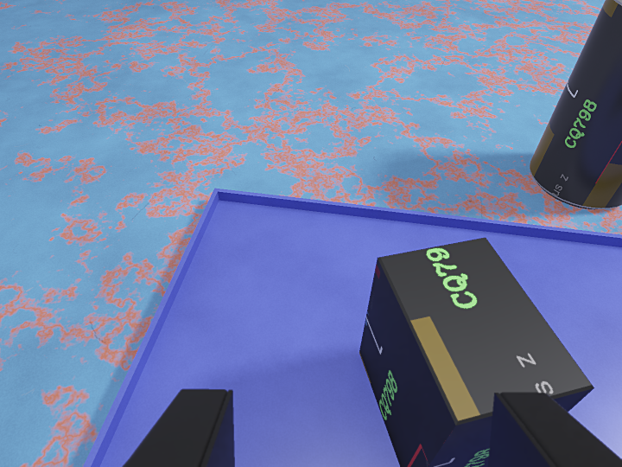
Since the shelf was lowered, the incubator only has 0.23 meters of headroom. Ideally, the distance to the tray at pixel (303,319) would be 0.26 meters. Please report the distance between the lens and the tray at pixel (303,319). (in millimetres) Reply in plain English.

Depth: 223 millimetres.

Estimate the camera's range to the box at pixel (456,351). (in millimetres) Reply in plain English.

Looks like 133 millimetres.

